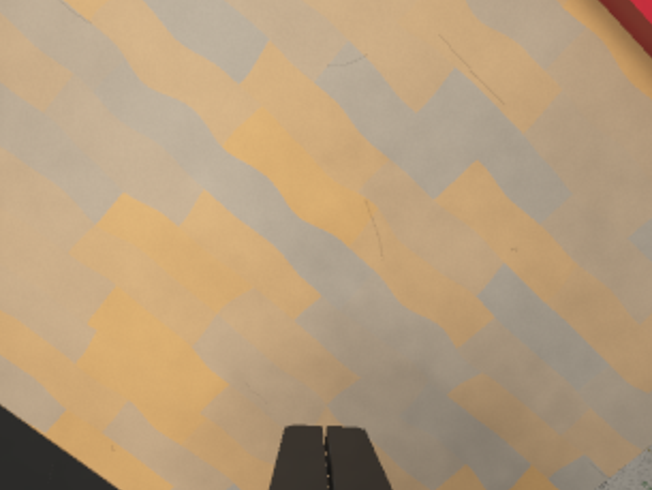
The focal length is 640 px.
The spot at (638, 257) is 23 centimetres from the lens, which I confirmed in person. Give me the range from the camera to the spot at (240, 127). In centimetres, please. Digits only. 20.8
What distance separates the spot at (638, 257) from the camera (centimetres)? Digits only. 23
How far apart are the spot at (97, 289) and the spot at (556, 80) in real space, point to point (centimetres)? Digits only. 16.5
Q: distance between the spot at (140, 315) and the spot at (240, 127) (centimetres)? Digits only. 7.5
